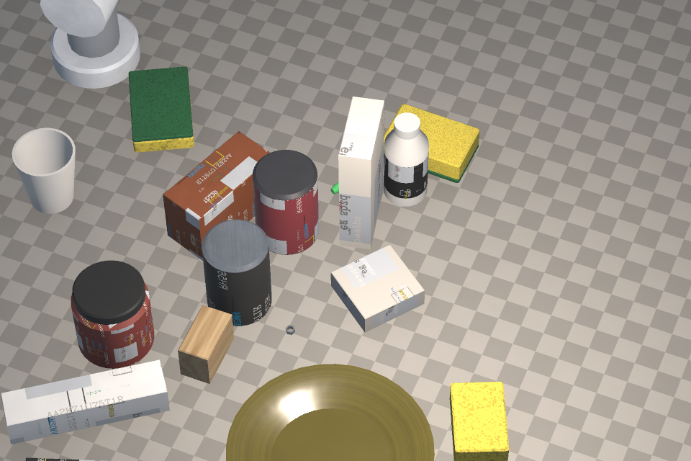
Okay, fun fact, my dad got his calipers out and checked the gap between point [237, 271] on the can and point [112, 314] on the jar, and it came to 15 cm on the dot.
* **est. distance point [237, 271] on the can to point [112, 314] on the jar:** 15 cm
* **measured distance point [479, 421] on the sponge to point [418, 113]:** 46 cm
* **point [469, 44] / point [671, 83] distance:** 27 cm
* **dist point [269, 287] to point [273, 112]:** 31 cm
